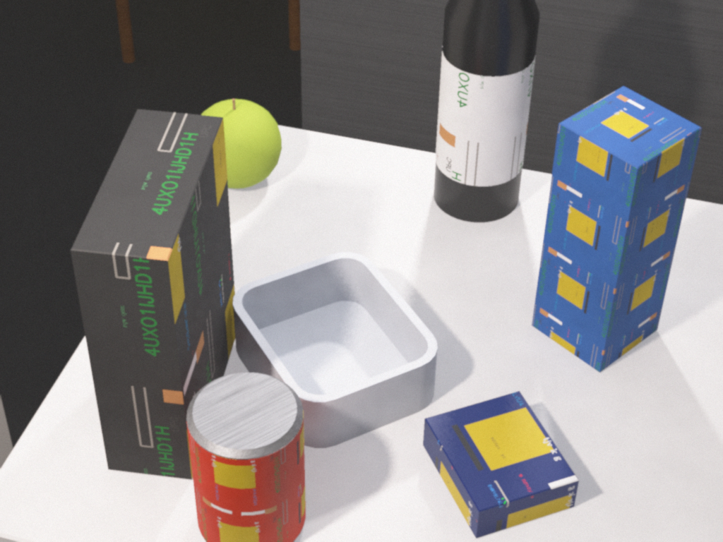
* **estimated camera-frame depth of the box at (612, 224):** 94.4 cm.
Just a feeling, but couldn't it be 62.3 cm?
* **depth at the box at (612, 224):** 94.4 cm.
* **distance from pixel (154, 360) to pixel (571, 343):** 34.2 cm.
